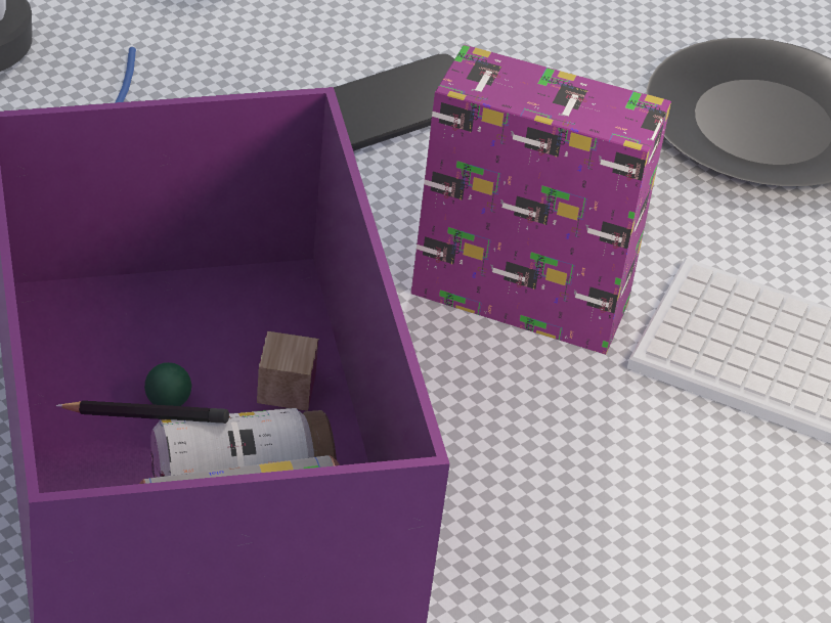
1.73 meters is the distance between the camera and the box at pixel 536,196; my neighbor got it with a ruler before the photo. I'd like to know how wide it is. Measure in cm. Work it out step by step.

Depth = 173.0 cm (from the question)
Edges: (426, 169), (642, 229)
Apparent size = sqrt((642 - 426)^2 + (229 - 169)^2) = 224 px
Focal length: about 2180 px
True size = depth * apparent size / focal length = 173.0 * 224 / 2180 = 17.8 cm
